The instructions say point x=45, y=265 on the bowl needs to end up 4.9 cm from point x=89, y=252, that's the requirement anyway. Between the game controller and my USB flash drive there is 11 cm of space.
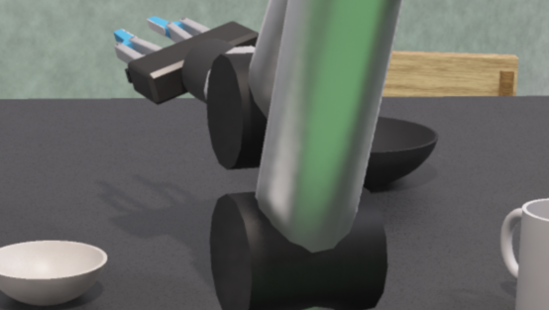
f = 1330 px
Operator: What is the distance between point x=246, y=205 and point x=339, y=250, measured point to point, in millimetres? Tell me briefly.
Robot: approx 69 mm
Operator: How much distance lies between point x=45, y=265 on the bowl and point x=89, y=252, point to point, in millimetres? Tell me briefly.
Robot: It comes to 41 mm.
